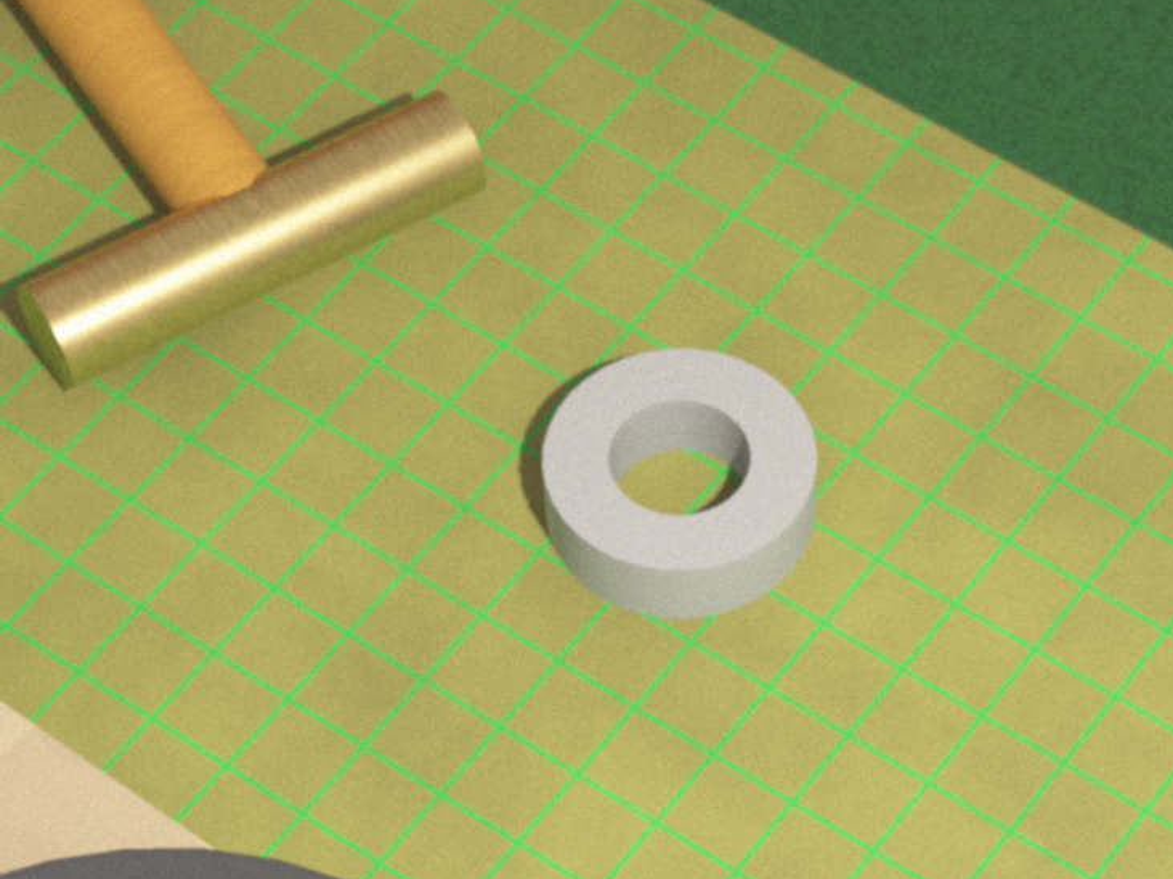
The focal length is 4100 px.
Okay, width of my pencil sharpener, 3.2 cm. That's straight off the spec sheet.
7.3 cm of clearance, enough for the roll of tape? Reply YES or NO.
YES

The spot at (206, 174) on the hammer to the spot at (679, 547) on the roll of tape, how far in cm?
15.1 cm

